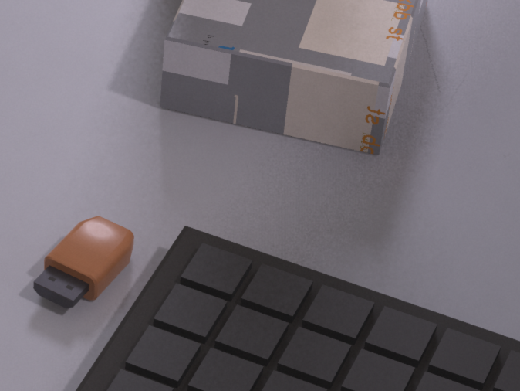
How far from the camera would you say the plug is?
63.5cm

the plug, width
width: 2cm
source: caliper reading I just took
2cm

